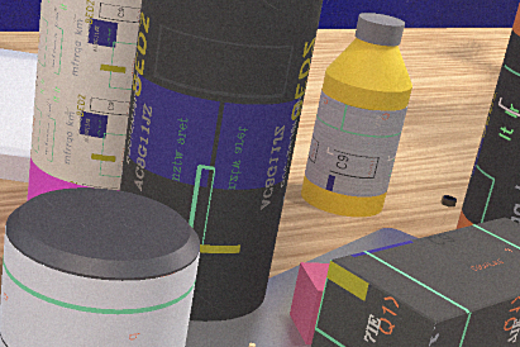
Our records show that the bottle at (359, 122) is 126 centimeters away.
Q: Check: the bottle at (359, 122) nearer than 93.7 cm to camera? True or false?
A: False
